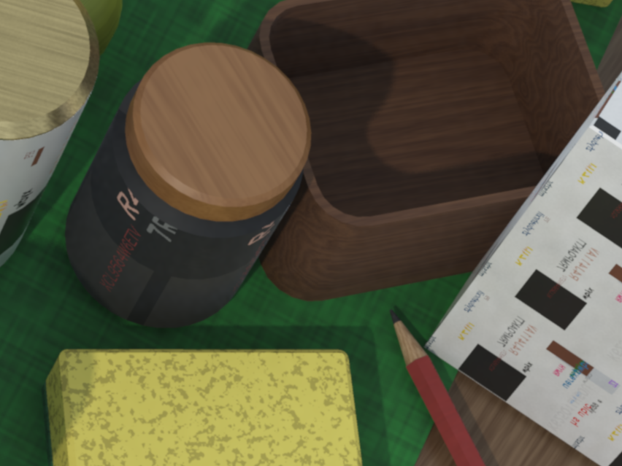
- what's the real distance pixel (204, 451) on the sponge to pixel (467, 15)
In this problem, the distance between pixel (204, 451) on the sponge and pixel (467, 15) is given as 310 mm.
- 310 mm
